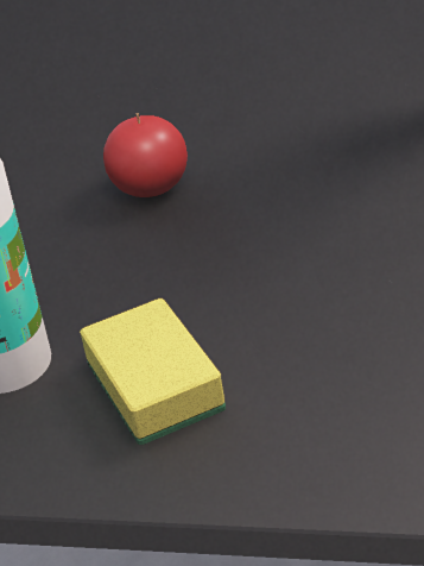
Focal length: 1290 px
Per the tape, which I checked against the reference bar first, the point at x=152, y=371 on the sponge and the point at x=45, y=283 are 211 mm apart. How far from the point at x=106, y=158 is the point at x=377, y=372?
It comes to 364 mm.
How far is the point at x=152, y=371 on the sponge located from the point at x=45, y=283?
I get 211 mm.
